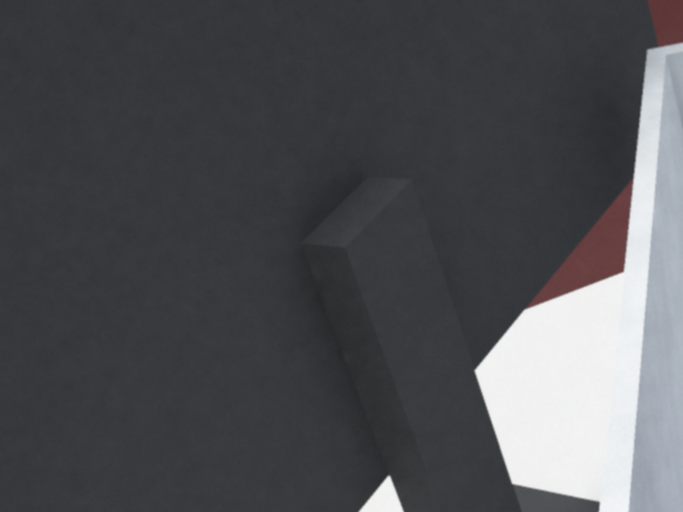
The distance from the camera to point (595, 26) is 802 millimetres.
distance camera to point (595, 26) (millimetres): 802
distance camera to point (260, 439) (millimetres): 625
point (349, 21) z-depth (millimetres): 647
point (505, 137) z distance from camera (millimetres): 745
